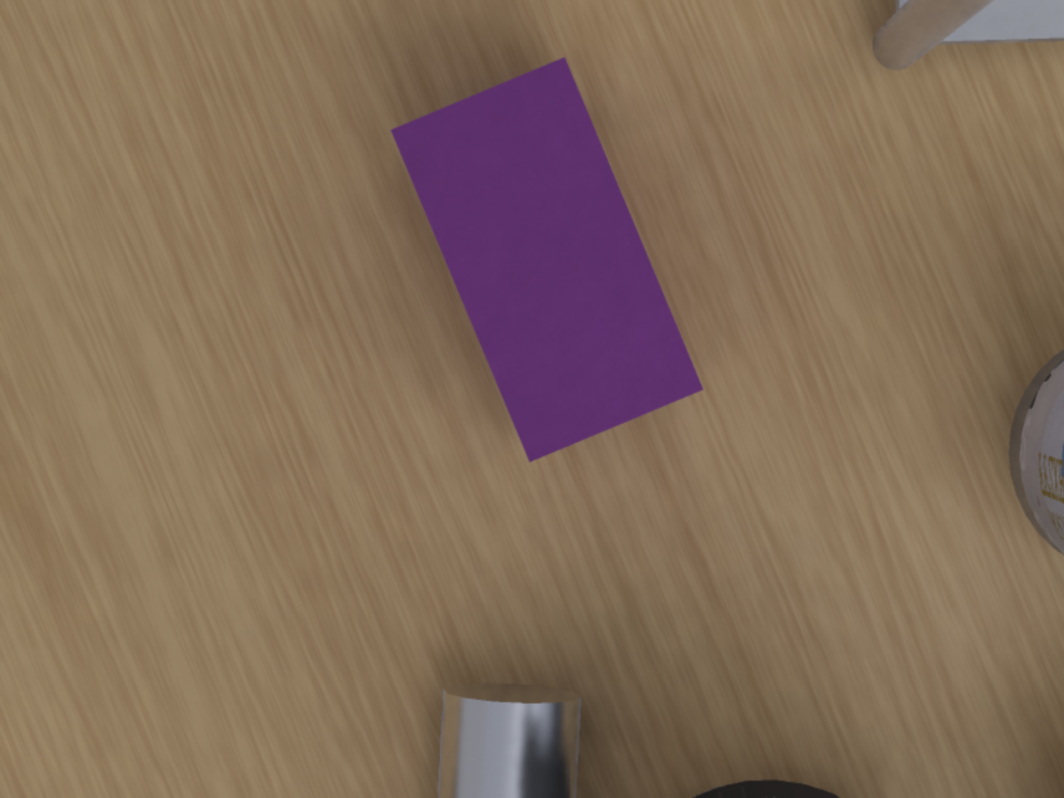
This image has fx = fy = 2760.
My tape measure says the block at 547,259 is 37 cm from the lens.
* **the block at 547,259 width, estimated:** 2.5 cm
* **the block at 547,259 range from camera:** 37 cm
